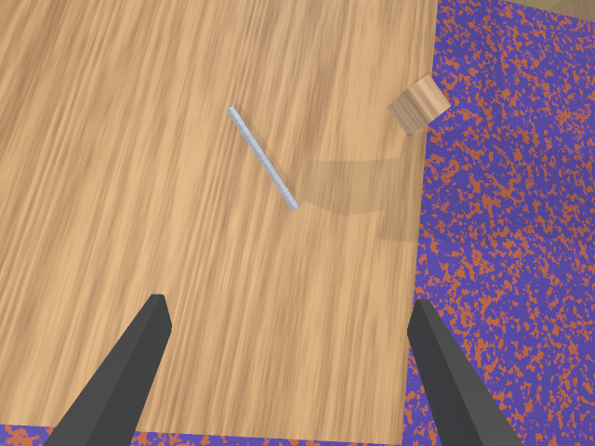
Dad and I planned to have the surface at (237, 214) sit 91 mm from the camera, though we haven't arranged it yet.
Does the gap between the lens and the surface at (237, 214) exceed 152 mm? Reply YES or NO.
YES

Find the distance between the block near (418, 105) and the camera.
About 207 mm from the camera.

